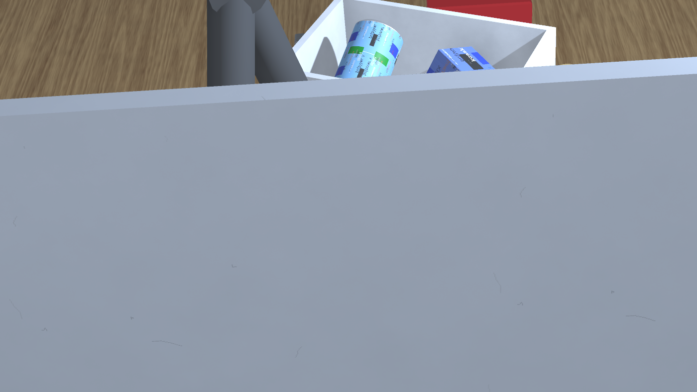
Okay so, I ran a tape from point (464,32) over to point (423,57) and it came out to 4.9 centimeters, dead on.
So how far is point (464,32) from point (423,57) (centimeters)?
4.9 centimeters
